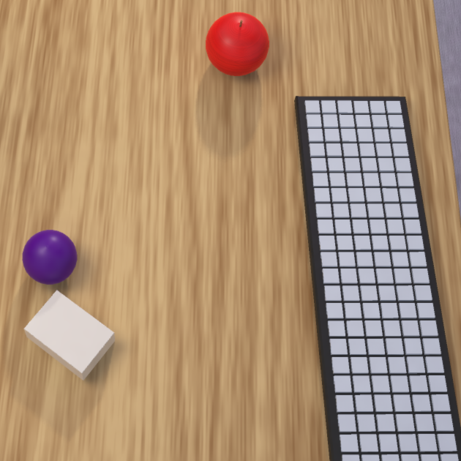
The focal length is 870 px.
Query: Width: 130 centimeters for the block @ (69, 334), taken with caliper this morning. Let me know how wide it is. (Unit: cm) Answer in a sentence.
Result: Roughly 5.4 centimeters. The 130 centimeters figure must have the wrong number or unit.
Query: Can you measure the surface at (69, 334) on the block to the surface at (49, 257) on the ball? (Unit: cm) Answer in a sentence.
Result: It comes to 8 centimeters.
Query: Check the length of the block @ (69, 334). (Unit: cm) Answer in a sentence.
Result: I'd say 7.8 centimeters.
